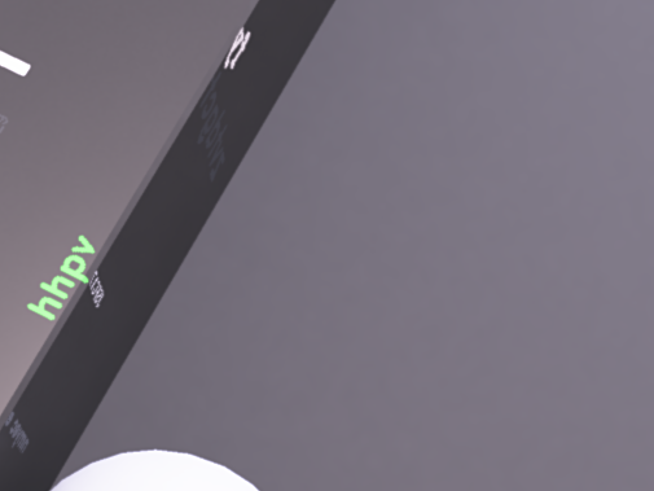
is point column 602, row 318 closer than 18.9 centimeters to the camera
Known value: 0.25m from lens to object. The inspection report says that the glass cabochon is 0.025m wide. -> No.
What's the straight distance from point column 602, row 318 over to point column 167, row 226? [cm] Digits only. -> 5.9
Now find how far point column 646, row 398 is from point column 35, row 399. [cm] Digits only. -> 8
